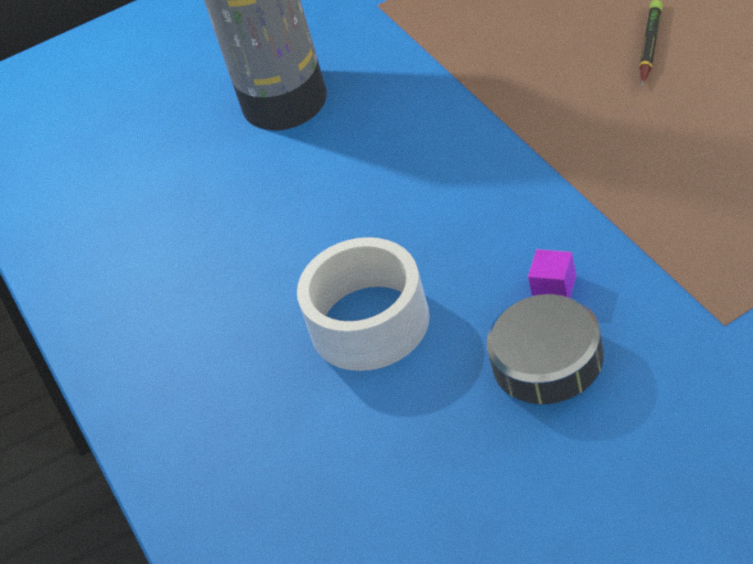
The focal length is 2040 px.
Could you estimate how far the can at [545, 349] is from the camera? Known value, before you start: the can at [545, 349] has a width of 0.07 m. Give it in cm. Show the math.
Real size = 7.0 cm (your figure)
Edges: (490, 363), (600, 335)
Size in the image = sqrt((600 - 490)^2 + (363 - 335)^2) = 114 px
Distance = focal length * real size / size in the image = 2040 * 7.0 / 114 = 125.3 cm
